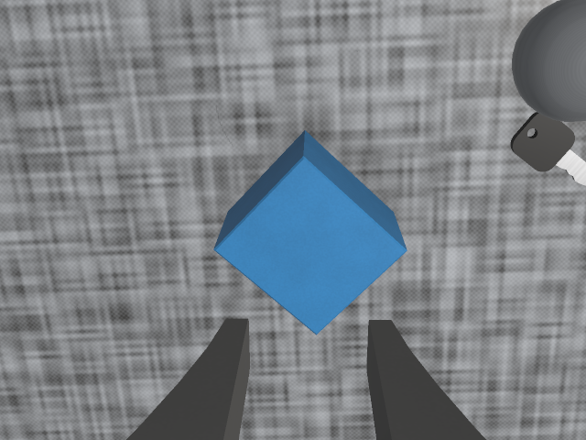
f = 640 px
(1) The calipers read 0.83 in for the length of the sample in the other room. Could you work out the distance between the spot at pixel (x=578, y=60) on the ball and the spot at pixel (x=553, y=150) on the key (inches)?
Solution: 2.2
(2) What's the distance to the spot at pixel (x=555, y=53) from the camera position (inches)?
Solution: 8
